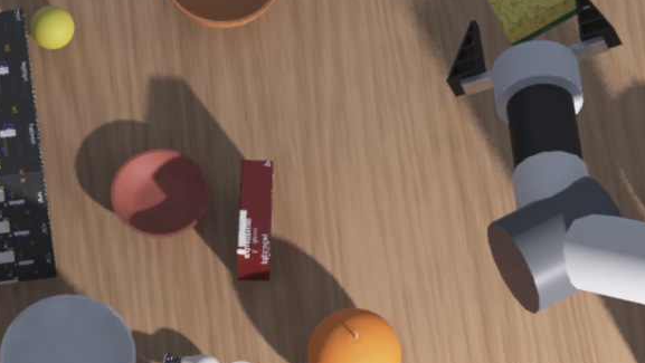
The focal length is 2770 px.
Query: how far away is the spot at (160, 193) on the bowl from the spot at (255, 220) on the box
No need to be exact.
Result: 0.1 metres
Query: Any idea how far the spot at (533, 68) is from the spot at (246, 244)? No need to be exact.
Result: 0.3 metres
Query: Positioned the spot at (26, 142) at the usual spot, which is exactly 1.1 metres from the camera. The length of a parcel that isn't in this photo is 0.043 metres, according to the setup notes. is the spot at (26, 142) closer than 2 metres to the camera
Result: Yes
